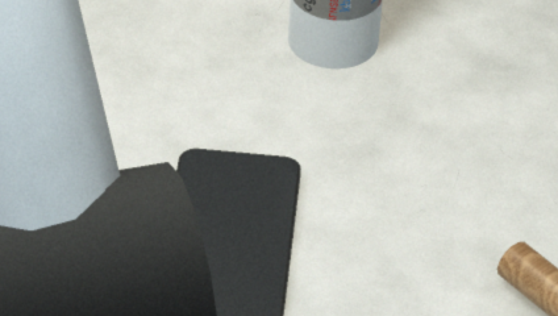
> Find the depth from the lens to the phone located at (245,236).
1.28 m
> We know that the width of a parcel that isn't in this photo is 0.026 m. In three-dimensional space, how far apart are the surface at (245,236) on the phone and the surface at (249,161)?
0.07 m
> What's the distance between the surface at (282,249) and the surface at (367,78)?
0.18 m
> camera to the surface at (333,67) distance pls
1.41 m
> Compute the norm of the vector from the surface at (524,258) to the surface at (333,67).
0.22 m
